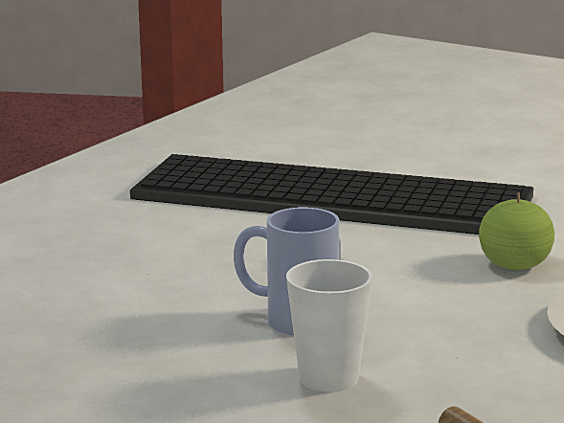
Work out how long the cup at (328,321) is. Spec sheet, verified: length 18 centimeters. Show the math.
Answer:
True span ~ 18.0 cm, as given
Answer: 18.0 cm
